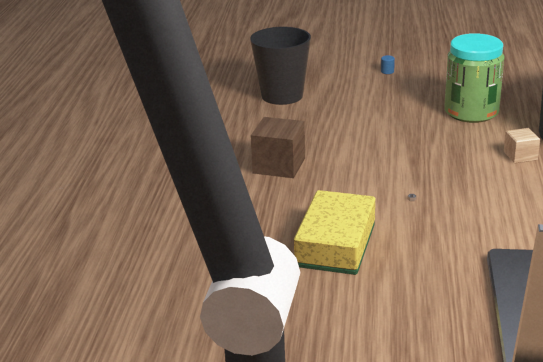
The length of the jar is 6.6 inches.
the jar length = 6.6 inches
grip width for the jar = 4 inches
